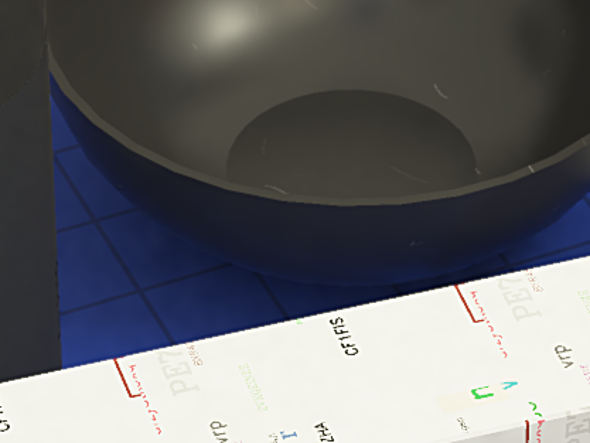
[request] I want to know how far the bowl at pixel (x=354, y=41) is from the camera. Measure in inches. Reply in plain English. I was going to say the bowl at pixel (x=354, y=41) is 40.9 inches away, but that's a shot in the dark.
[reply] Looks like 54.8 inches.
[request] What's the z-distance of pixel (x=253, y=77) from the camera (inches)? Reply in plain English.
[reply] Roughly 54.4 inches.
